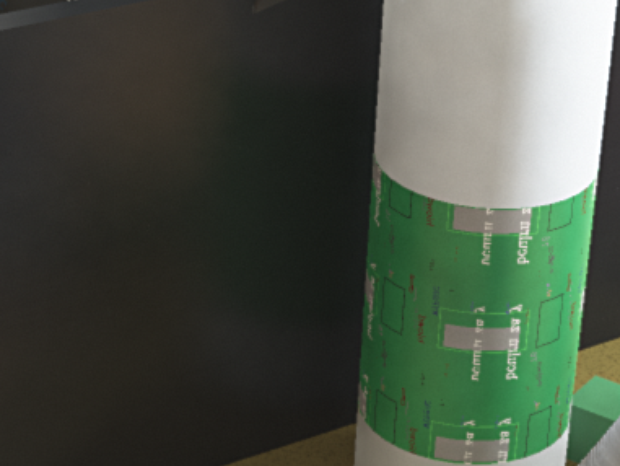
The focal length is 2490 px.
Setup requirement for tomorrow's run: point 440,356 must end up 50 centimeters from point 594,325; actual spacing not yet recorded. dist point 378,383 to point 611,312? Roughly 19.3 centimeters in a straight line.
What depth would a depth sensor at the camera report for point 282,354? About 104.7 centimeters.
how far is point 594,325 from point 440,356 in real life About 19.7 centimeters.
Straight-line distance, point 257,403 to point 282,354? 2.3 centimeters or so.
